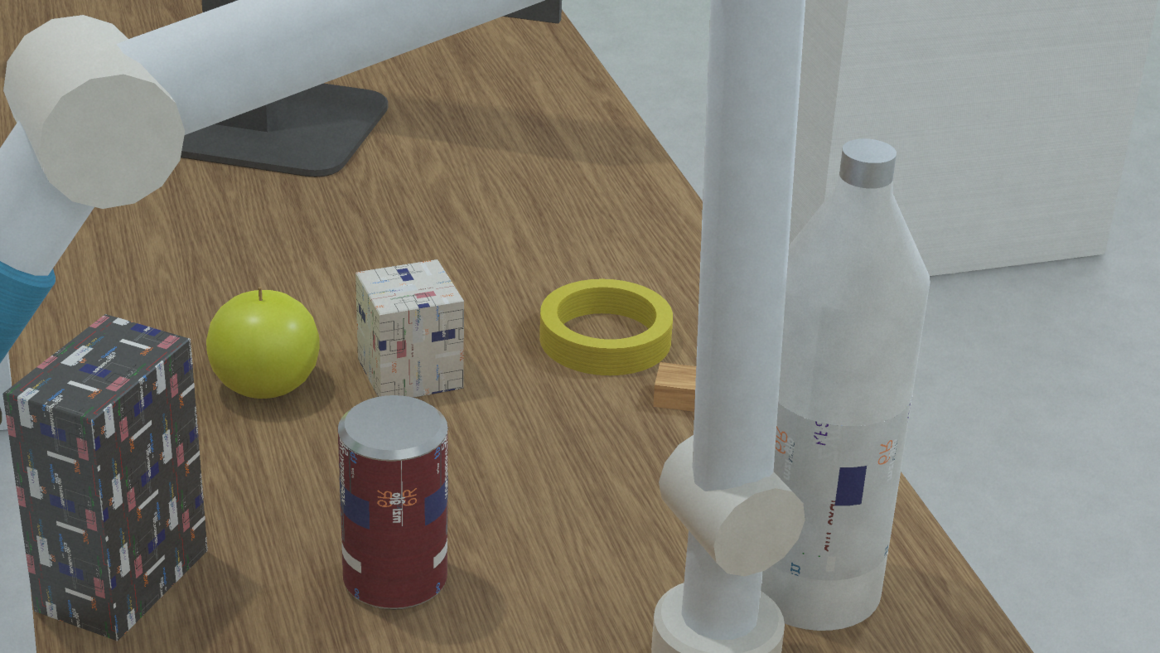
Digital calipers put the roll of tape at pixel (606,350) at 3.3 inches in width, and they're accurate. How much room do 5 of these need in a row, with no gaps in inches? 16.5 inches
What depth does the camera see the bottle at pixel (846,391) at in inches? Roughly 36.9 inches
